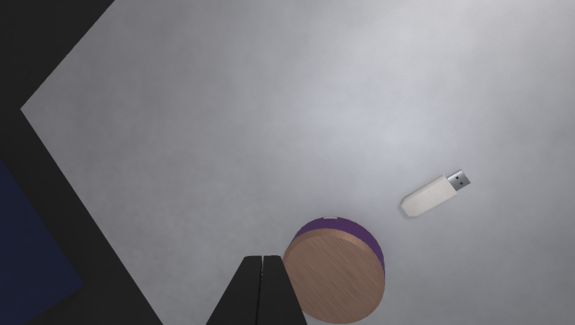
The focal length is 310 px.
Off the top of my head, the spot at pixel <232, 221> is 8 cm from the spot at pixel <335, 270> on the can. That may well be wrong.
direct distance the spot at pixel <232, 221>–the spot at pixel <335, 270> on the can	11 cm.
